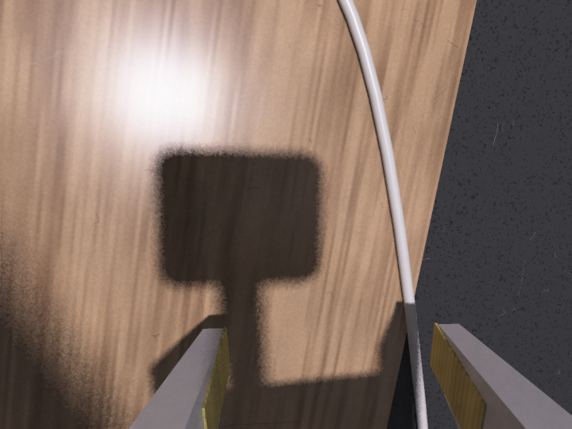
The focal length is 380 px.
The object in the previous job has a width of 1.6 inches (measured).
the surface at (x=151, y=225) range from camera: 4.8 inches
